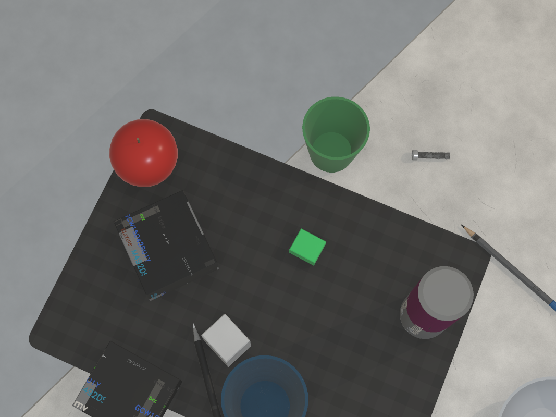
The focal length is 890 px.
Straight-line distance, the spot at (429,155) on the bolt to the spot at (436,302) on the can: 23.3 centimeters.
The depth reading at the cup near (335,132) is 103.5 centimeters.
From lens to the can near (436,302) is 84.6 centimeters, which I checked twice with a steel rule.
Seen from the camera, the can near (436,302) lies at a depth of 84.6 centimeters.
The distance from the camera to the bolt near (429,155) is 102.2 centimeters.
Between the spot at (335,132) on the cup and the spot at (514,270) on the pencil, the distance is 25.5 centimeters.
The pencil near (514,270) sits 98.7 centimeters from the camera.
